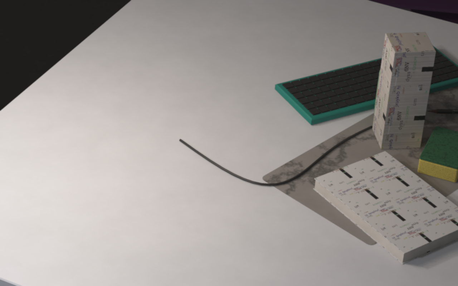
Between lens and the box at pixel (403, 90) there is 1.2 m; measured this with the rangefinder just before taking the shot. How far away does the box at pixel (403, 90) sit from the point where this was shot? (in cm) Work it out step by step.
Distance = 120.0 cm (from the question)
No estimate is needed, so the answer is 120.0 cm.
